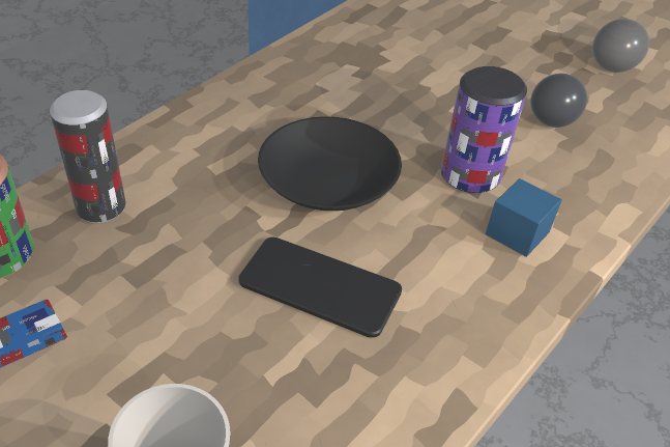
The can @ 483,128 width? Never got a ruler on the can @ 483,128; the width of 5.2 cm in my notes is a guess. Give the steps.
Depth ≈ 74.4 cm
Opposite edges: (451, 120), (512, 138)
Span in the image = √((512 − 451)² + (138 − 120)²) = 64 px
Focal length ≈ 730 px
Actual span = depth × span in the image ÷ focal length = 74.4 × 64 ÷ 730 = 6.5 cm
